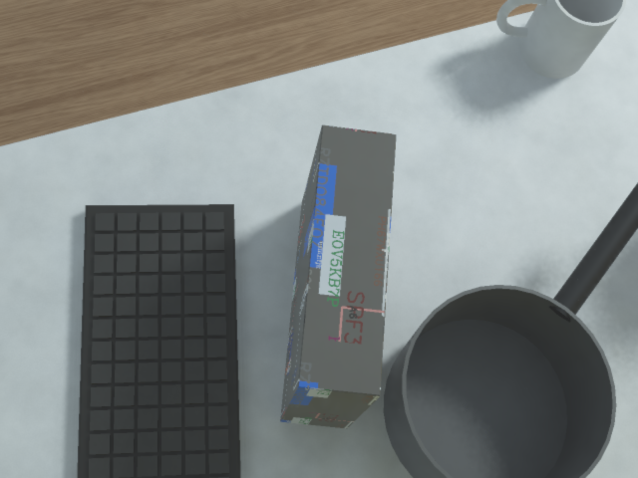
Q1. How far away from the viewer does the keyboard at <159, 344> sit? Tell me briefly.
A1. Estimated at 786 millimetres.

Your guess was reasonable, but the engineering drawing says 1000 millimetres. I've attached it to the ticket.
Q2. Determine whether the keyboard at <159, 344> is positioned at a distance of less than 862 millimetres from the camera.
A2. No.

